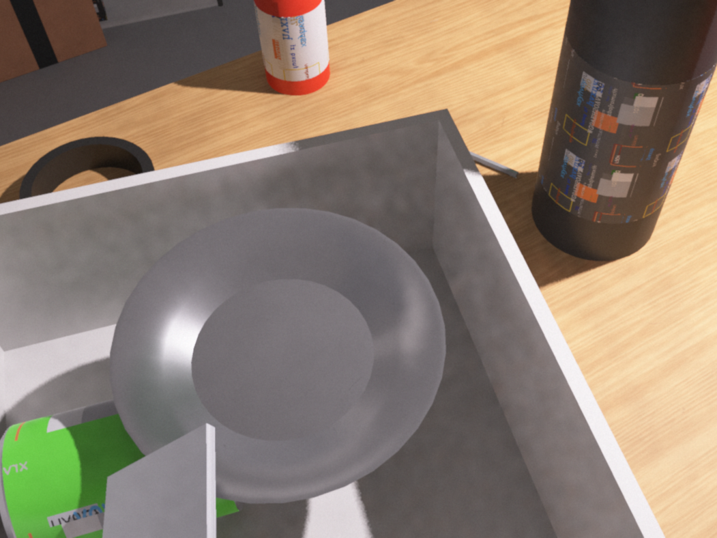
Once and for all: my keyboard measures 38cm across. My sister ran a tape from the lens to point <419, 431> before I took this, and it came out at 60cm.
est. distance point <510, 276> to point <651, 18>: 18cm.
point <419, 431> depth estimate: 60cm.
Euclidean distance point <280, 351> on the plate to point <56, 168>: 34cm.
